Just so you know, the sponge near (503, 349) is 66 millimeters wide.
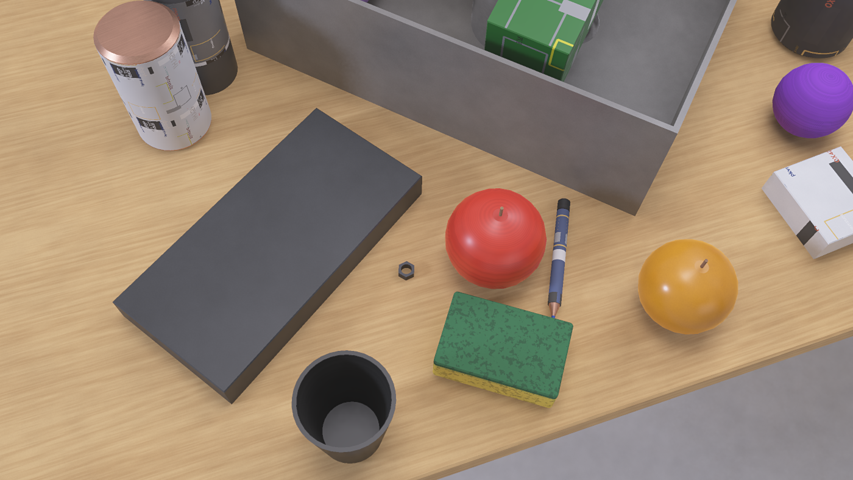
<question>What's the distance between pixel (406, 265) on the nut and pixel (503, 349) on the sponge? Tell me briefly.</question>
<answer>It comes to 114 millimeters.</answer>
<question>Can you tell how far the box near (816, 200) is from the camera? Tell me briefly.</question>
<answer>The camera is 657 millimeters from the box near (816, 200).</answer>
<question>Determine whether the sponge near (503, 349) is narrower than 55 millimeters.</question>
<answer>no</answer>
